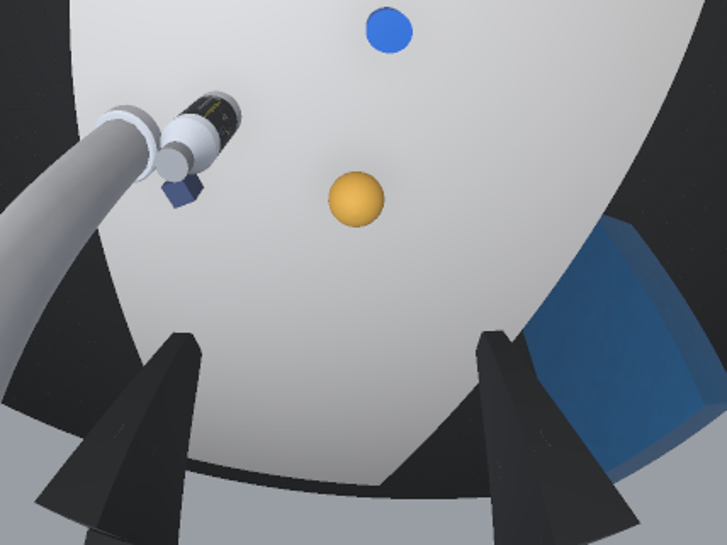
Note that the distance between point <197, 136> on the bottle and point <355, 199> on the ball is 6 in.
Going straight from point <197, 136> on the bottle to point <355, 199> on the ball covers 6 in.
